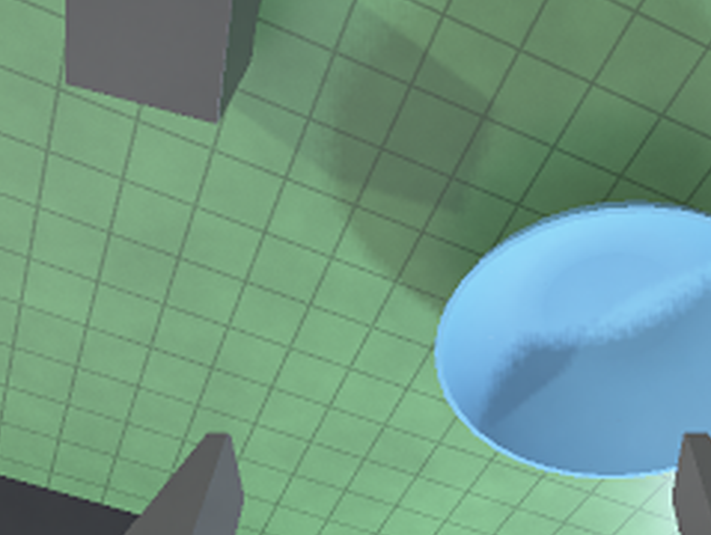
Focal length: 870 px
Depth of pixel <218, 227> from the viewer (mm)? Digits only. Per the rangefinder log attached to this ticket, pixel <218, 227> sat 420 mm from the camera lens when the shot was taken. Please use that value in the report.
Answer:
420
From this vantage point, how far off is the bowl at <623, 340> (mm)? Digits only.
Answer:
423
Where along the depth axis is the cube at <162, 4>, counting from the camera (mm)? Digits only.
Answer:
297
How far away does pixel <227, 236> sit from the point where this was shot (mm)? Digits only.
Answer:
423
